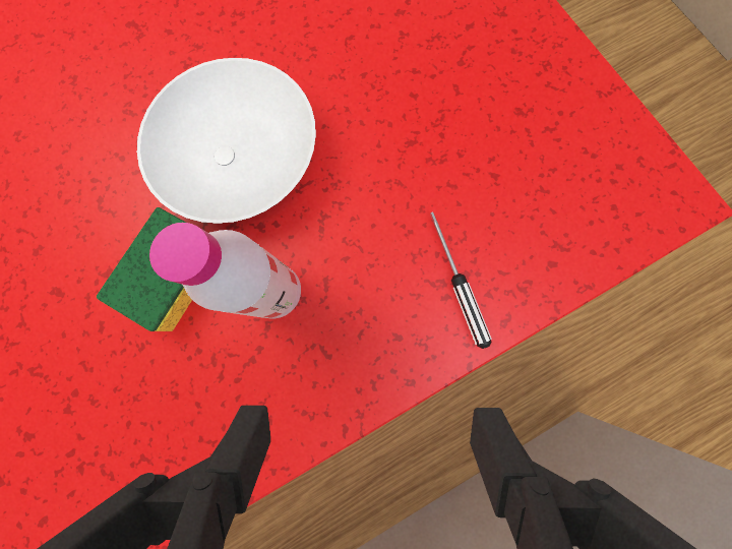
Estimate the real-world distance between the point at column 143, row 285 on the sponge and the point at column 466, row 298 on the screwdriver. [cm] 27.7
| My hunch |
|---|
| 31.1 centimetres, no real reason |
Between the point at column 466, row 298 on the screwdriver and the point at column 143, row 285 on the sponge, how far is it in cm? 27.7
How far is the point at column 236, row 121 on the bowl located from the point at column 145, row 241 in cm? 14.8
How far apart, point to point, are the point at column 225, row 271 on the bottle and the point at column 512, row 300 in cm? 24.2
